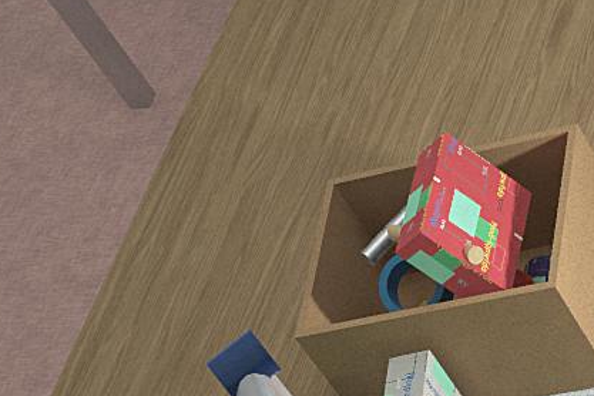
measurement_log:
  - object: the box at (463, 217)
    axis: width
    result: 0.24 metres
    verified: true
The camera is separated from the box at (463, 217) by 4.55 metres.
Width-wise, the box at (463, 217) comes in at 0.24 metres.
